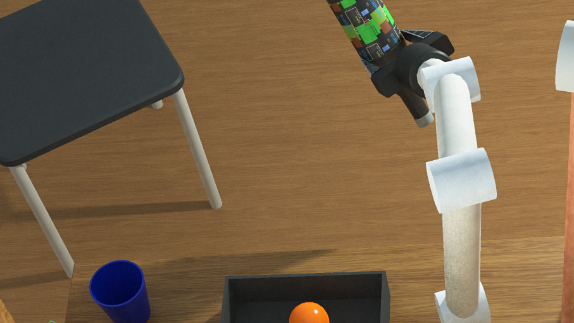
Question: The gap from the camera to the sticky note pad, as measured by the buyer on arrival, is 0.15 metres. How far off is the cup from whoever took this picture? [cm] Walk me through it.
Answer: Actual size ≈ 11.4 cm
Endpoints: (101, 266), (148, 319)
Size in the image = √((148 − 101)² + (319 − 266)²) = 71 px
Focal length ≈ 1360 px
Distance from the camera = focal length × actual size / size in the image = 1360 × 11.4 / 71 = 218.4 cm
